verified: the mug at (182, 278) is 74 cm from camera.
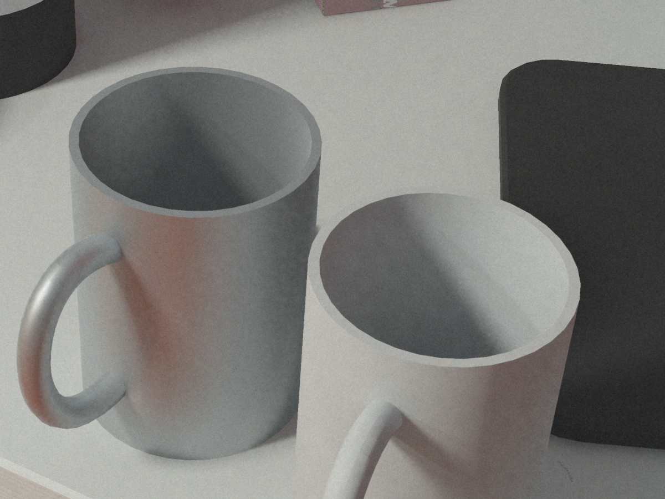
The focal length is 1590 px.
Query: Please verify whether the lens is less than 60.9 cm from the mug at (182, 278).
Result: No
